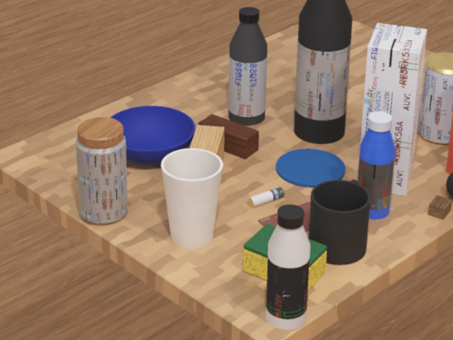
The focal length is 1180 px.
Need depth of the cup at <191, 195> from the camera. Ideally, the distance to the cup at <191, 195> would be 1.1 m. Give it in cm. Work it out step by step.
True size ≈ 12.5 cm
Opposite edges: (192, 148), (192, 248)
Apparent size = 248 − 148 = 100 px
Distance = focal length × true size / apparent size = 1180 × 12.5 / 100 = 147.5 cm
